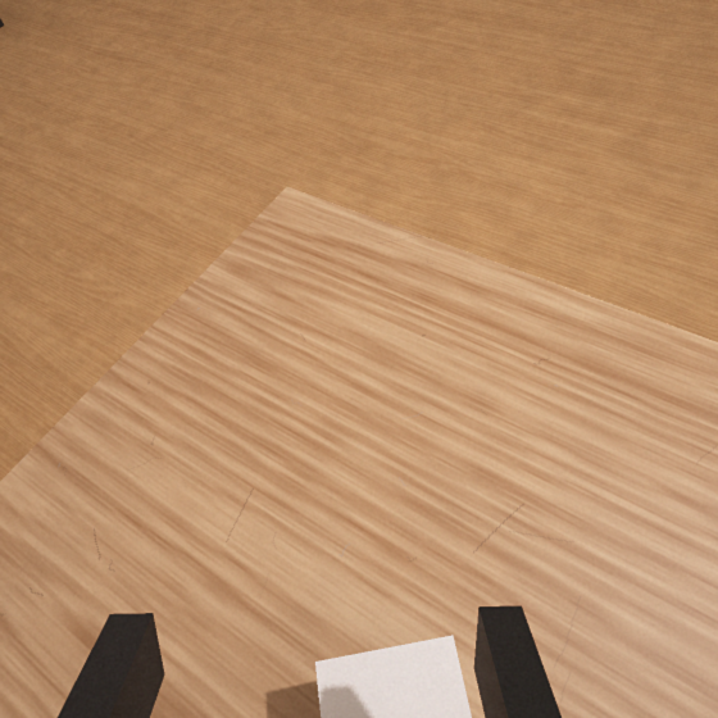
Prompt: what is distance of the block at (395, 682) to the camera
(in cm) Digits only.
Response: 19.5

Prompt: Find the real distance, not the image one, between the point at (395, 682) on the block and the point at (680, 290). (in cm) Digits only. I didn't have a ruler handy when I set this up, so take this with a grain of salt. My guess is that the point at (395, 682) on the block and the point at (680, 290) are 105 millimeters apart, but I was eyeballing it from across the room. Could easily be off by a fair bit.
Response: 113.5

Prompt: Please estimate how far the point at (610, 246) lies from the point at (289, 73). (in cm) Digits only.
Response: 110.4

